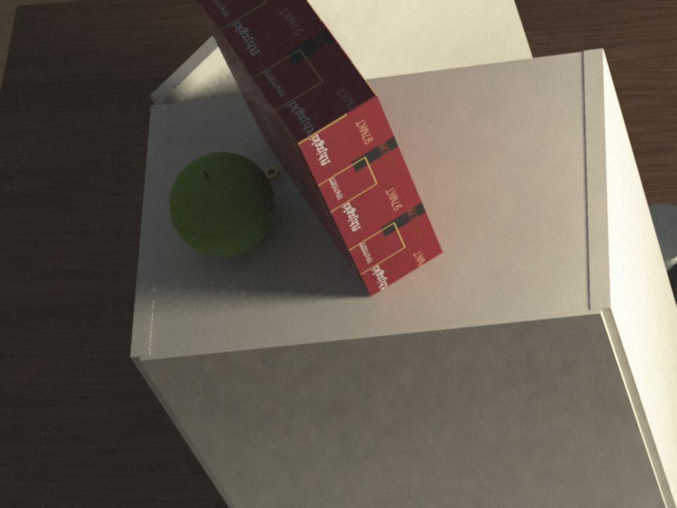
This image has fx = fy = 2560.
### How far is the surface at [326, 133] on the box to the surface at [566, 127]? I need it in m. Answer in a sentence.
In the real scene, the surface at [326, 133] on the box and the surface at [566, 127] are separated by 0.26 m, point to point.

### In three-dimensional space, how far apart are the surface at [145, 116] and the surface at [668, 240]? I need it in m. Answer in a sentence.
The distance from the surface at [145, 116] to the surface at [668, 240] is 0.67 m.

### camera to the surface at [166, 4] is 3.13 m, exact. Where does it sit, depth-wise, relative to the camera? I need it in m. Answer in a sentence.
The distance between the lens and the surface at [166, 4] is 3.13 m.

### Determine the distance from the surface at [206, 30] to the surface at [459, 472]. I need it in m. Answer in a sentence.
Measured point to point, the surface at [206, 30] and the surface at [459, 472] are 1.06 m apart.

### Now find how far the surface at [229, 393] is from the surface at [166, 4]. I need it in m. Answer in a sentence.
The segment joining the surface at [166, 4] and the surface at [229, 393] has a length of 1.15 m.

